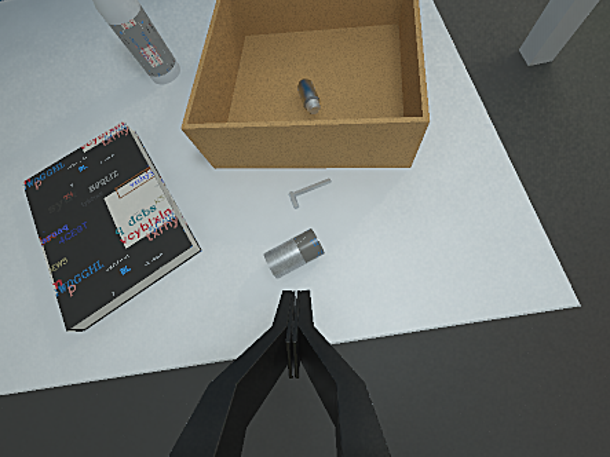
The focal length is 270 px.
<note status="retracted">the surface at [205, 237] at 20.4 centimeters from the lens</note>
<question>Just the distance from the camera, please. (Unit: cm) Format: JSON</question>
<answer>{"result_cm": 34.5}</answer>
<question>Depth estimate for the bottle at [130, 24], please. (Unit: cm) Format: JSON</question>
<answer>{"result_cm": 36.9}</answer>
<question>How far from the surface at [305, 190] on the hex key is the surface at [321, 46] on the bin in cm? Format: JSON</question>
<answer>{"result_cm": 25.9}</answer>
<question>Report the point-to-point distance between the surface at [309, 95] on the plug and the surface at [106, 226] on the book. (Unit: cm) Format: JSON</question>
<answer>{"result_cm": 31.4}</answer>
